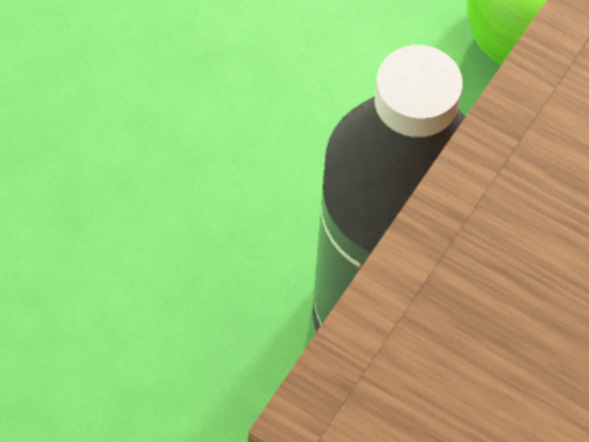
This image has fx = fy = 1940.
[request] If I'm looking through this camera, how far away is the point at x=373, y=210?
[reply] 28.1 inches.
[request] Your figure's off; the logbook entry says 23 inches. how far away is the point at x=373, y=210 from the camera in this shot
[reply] 23 inches.
